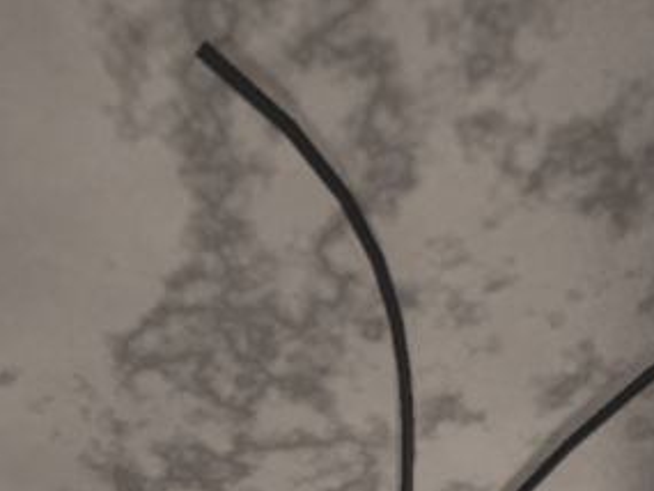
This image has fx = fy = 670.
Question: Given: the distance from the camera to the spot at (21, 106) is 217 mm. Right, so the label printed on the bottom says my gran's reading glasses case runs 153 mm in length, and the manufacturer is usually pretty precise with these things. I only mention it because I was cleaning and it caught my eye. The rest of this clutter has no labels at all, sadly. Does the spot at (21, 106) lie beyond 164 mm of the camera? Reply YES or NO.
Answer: YES

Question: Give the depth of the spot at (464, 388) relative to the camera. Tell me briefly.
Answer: Depth: 255 mm.

